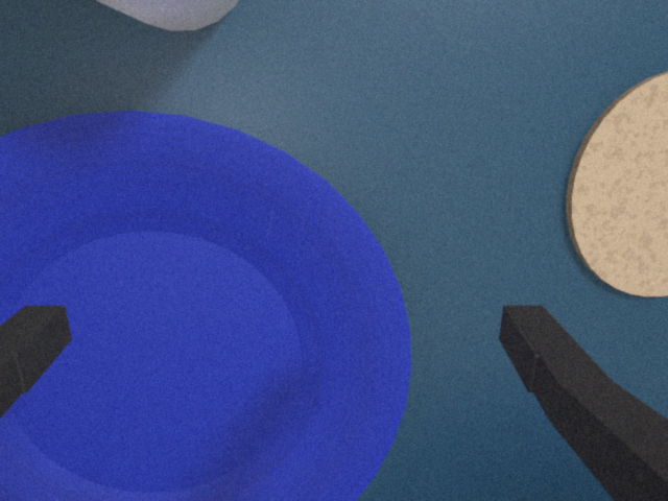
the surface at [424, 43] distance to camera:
19.4 centimetres
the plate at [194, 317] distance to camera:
20.3 centimetres
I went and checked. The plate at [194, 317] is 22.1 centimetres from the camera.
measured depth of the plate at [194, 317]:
22.1 centimetres
